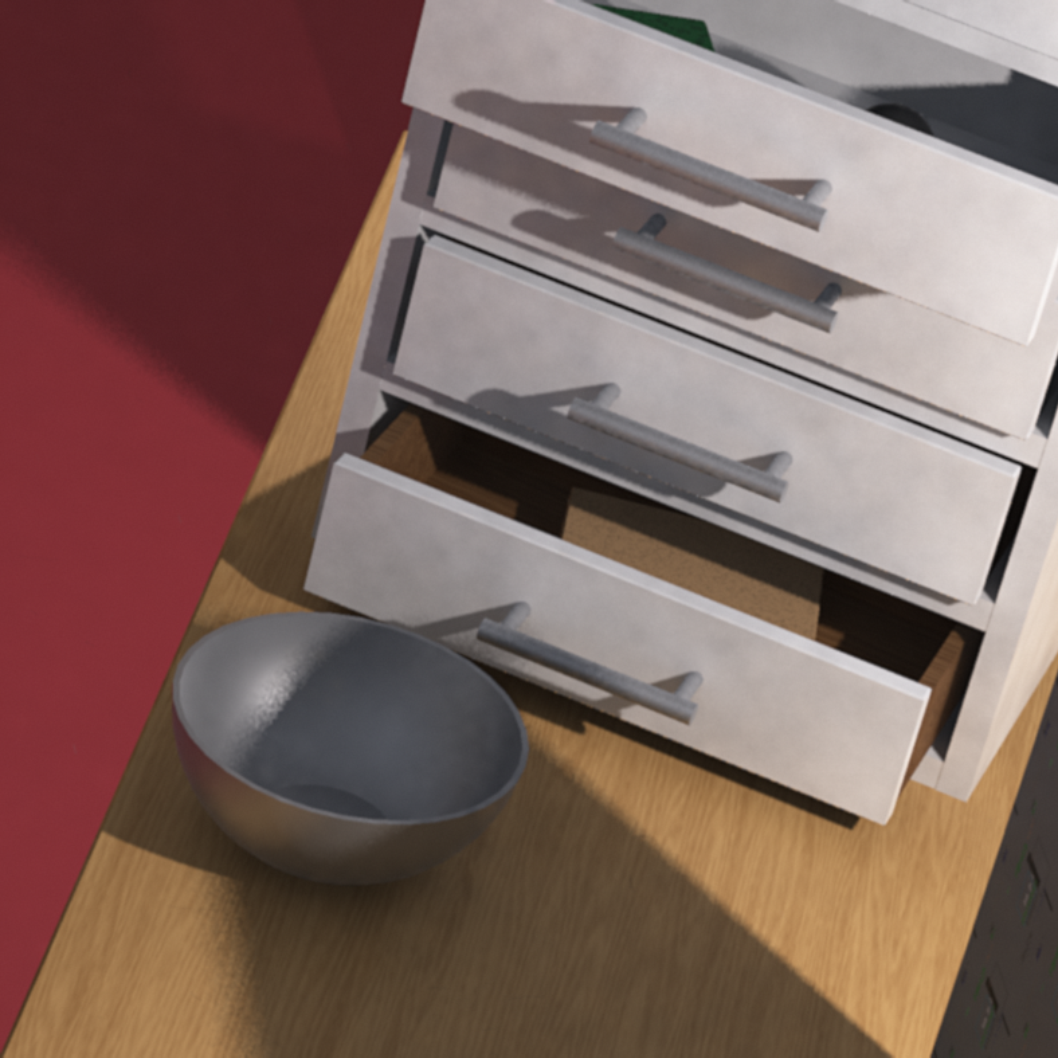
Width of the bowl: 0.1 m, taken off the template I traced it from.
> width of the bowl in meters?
I'll go with the given 0.1 m.
